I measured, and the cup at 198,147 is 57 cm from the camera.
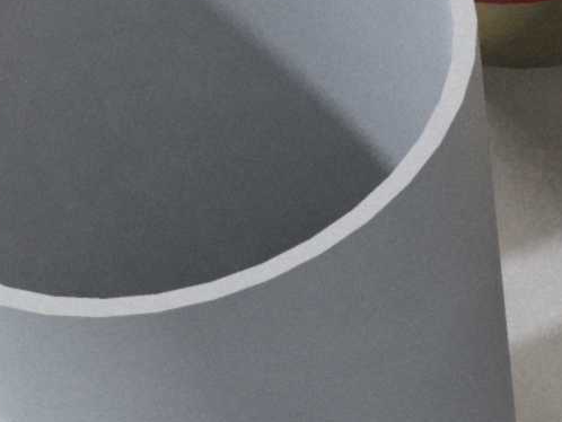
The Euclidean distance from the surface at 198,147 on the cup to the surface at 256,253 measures 2 cm.
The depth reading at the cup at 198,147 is 57 cm.
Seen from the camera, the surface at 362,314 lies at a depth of 51 cm.
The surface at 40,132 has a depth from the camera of 56 cm.
